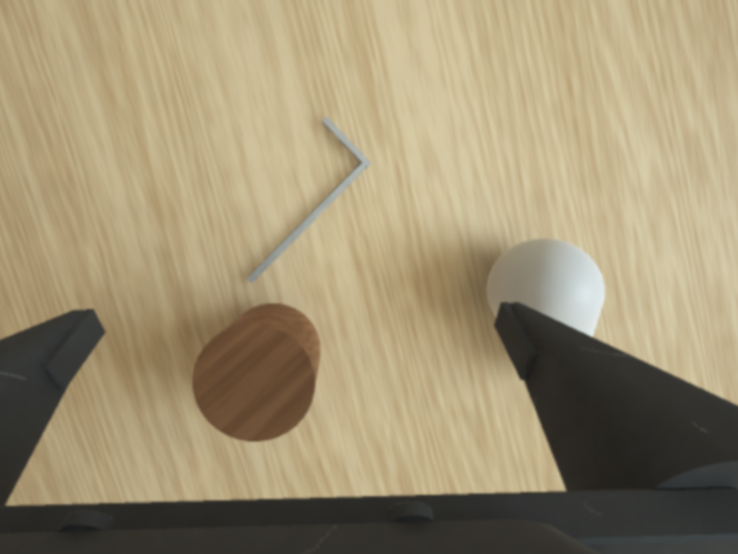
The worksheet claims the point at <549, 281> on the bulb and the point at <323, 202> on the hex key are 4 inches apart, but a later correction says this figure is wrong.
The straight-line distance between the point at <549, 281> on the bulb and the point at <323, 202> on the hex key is 3.4 inches.
